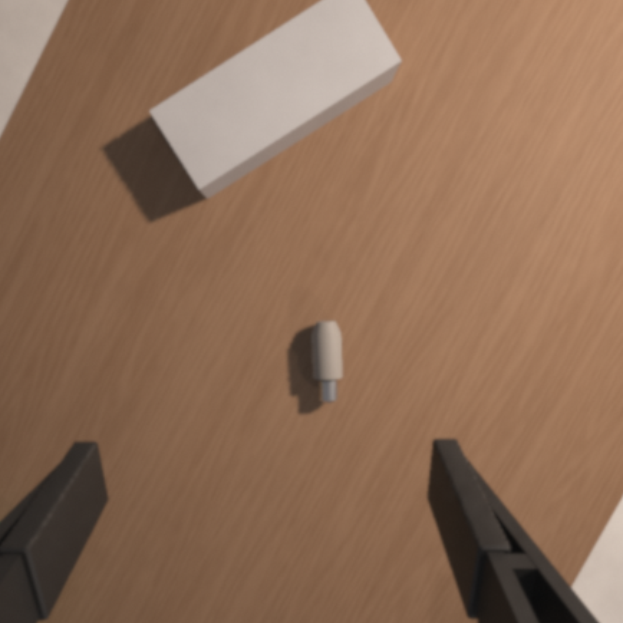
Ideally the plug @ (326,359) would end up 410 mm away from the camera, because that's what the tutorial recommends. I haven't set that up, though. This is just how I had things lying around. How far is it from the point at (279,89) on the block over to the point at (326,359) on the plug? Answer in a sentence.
From the point at (279,89) on the block to the point at (326,359) on the plug it is 144 mm.

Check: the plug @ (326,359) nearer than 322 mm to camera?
Yes

